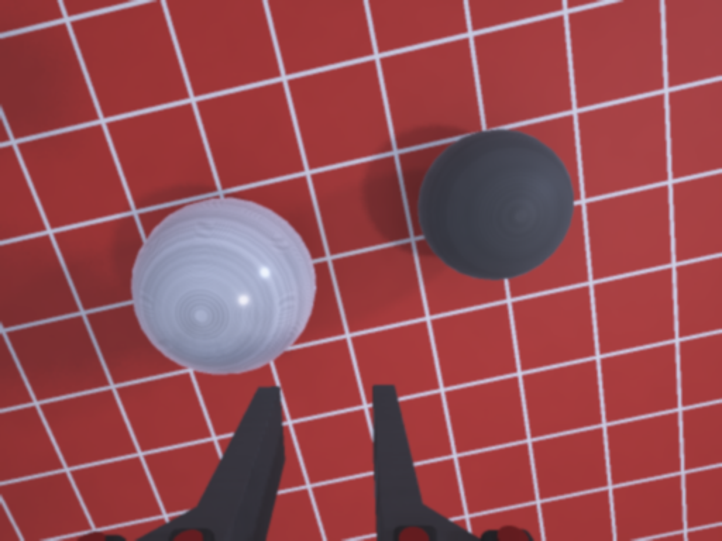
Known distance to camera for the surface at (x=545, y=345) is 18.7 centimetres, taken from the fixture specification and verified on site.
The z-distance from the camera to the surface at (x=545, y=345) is 18.7 centimetres.
